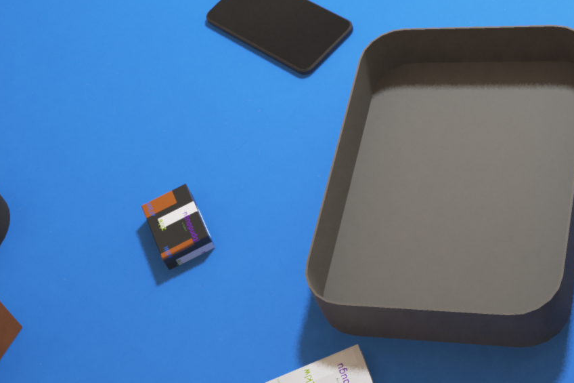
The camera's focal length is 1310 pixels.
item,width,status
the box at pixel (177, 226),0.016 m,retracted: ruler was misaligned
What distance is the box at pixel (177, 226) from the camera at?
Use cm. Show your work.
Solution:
Actual span ≈ 4.8 cm
Endpoints: (153, 237), (201, 216)
Span in pixels = √((201 - 153)² + (237 - 216)²) = 52 px
Distance = focal length × actual span / span in pixels = 1310 × 4.8 / 52 = 120.9 cm
